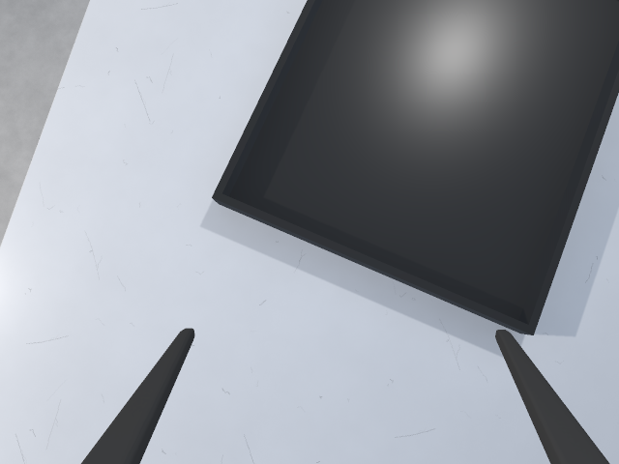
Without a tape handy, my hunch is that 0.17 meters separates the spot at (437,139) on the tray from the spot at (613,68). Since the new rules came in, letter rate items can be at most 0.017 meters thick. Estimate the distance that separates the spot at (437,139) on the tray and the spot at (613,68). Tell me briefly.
~0.151 meters

